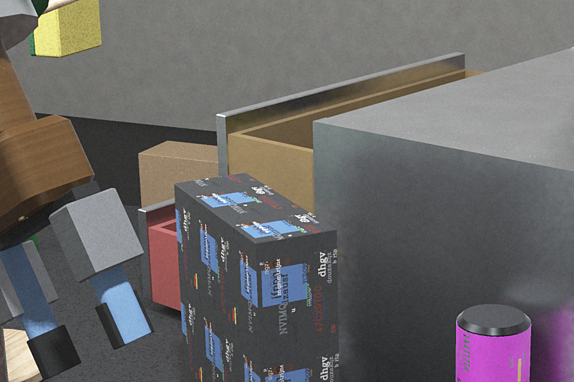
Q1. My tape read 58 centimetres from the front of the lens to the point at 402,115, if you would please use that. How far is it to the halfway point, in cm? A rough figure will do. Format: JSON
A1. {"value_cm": 29}

